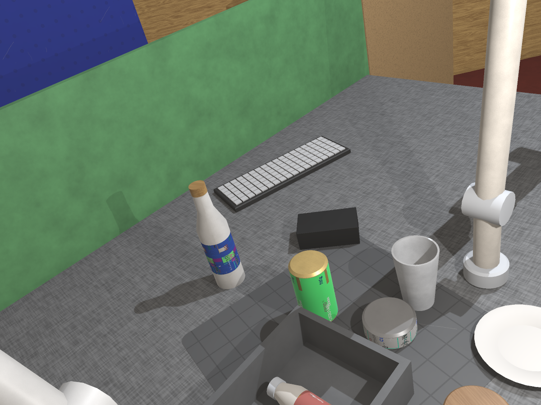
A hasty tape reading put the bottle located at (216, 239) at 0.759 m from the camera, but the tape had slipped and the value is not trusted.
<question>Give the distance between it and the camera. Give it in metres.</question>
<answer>I'd say 0.88 m.</answer>
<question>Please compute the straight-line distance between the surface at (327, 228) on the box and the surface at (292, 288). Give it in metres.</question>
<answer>Close to 0.143 m.</answer>
